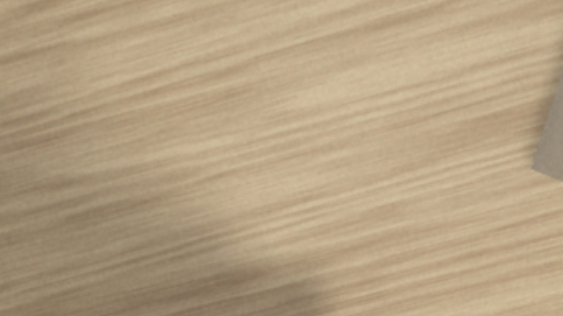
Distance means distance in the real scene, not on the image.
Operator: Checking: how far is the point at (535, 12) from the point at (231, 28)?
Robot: approx 10.3 centimetres
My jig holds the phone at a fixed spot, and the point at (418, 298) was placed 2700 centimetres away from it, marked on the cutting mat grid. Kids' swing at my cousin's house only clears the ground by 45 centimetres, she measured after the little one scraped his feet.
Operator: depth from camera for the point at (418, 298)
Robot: I think there's been a mix-up: it looks like 17.7 centimetres, not 2700 centimetres.
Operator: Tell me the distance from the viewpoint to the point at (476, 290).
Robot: Around 17.8 centimetres.
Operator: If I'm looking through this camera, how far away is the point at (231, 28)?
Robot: Around 14.9 centimetres.
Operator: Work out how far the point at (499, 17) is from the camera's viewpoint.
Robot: 15.5 centimetres.
